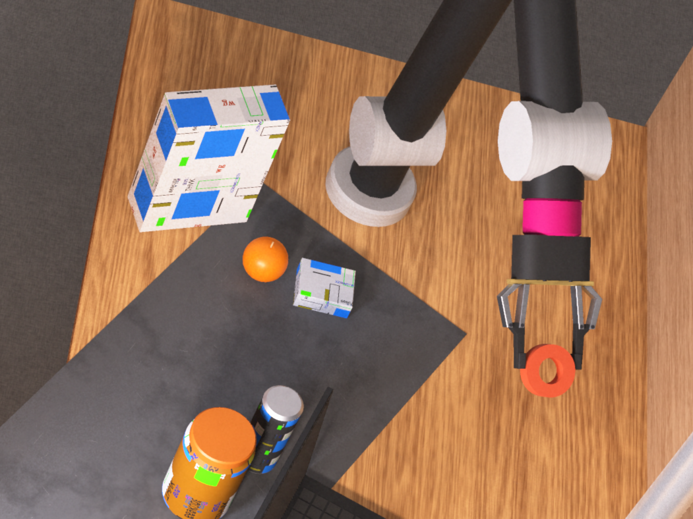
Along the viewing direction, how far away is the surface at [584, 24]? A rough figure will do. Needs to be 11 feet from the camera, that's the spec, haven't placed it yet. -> Somewhere near 17 feet.
